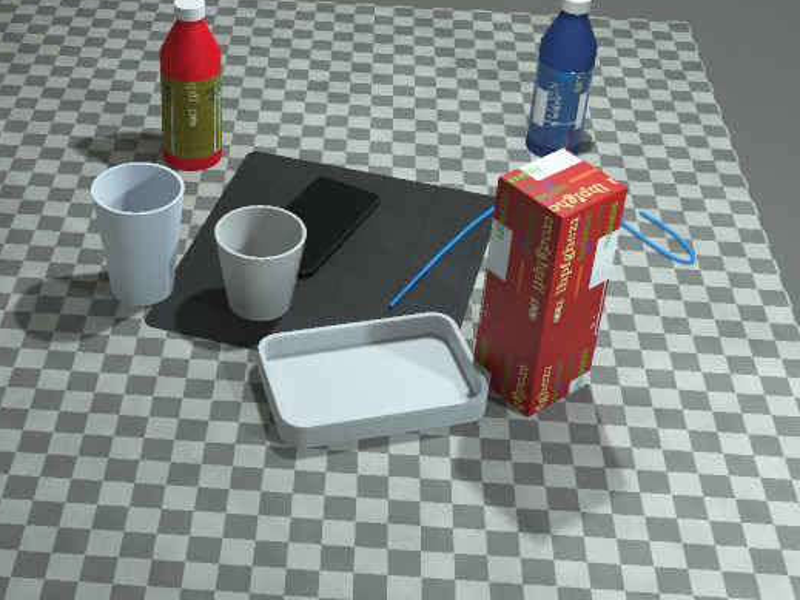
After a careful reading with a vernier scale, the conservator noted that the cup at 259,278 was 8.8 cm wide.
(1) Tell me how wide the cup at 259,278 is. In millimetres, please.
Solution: 88 mm, as you mentioned.
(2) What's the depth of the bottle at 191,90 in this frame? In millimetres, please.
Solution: 1749 mm.
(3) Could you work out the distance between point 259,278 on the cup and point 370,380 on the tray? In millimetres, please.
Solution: It comes to 167 mm.
